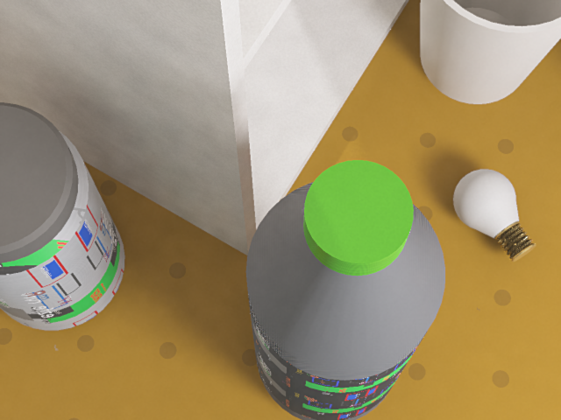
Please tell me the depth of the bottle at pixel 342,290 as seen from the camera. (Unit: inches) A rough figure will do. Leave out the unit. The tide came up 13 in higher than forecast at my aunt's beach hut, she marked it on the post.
12
